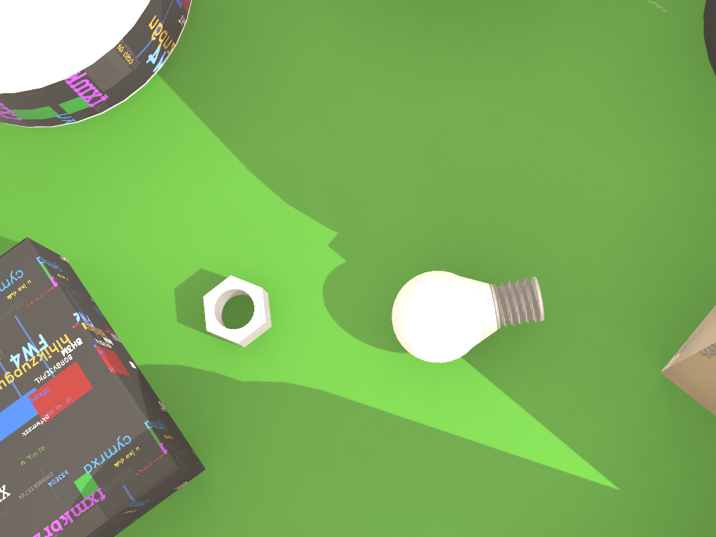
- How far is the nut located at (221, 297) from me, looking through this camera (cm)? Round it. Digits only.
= 27
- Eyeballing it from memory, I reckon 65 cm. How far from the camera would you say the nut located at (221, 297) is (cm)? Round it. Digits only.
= 27
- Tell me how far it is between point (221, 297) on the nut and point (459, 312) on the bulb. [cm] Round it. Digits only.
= 7
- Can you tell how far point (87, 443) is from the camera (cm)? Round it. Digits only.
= 24
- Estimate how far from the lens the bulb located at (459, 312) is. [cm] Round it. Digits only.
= 25
